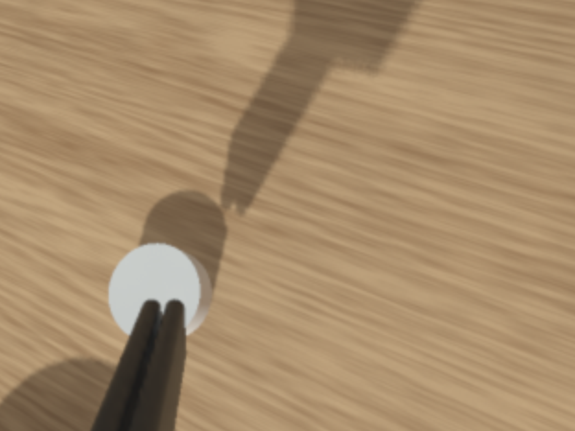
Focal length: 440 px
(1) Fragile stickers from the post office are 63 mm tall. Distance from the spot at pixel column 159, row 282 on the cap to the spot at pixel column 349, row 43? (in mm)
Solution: 109
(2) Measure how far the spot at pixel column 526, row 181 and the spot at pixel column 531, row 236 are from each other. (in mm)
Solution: 17
